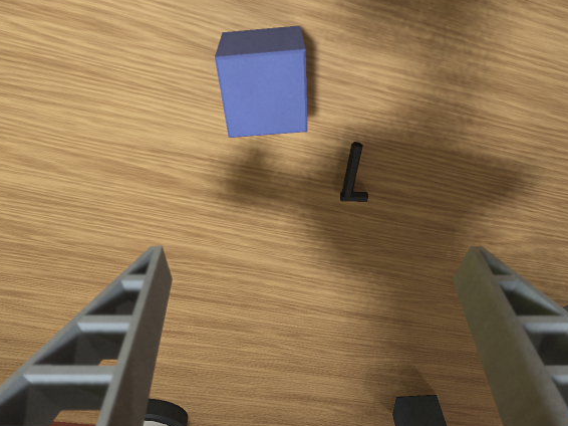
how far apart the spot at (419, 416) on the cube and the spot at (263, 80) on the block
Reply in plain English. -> About 42.3 centimetres apart.
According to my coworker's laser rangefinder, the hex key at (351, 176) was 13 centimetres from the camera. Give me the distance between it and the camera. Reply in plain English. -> 13 centimetres from the camera.
